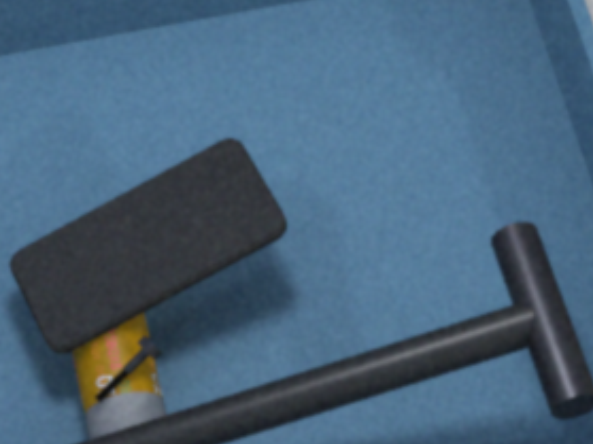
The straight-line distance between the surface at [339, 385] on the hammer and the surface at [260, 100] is 0.25 m.
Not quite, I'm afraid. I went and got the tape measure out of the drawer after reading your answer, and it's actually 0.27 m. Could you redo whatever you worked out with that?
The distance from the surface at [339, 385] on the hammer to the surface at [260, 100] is 0.27 m.
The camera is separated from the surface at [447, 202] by 1.45 m.
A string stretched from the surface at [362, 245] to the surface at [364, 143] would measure 0.08 m.
